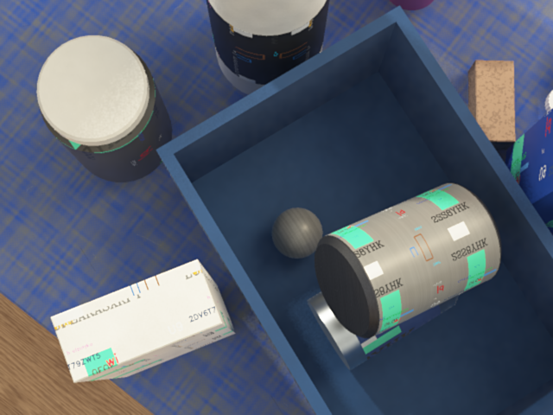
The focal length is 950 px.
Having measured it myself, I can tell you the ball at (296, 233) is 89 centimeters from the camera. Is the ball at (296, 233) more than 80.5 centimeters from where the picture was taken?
yes

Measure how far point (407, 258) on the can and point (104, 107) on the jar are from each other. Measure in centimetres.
roughly 27.8 centimeters

